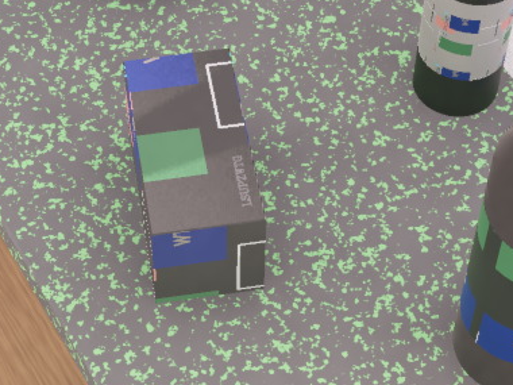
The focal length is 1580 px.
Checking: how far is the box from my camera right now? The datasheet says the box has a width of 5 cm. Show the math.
True size = 5.0 cm (from the question)
Endpoints: (136, 184), (253, 165)
Size in pixels = √((253 − 136)² + (184 − 165)²) = 119 px
Distance = focal length × true size ÷ size in pixels = 1580 × 5.0 ÷ 119 = 66.4 cm
